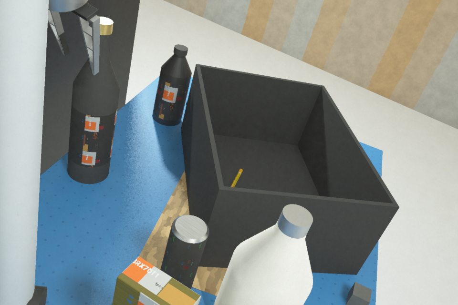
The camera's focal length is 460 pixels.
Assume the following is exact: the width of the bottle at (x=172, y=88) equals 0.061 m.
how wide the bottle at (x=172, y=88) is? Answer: 0.061 m.
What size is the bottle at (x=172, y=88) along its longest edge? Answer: 0.173 m.
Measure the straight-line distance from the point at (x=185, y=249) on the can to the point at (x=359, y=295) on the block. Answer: 0.295 m.
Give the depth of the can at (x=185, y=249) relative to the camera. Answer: 0.572 m.
